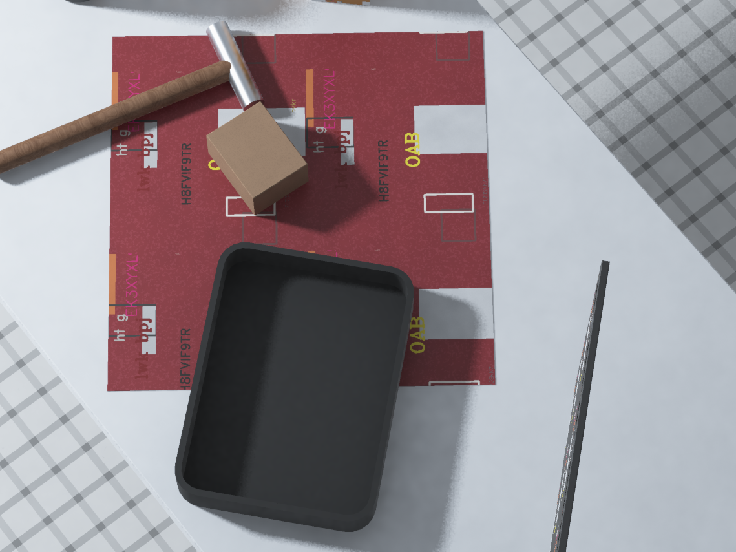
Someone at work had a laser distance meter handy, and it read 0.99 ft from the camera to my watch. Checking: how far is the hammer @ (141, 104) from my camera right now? 11 ft
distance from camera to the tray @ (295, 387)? 10.7 ft
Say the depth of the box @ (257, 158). 10.8 ft
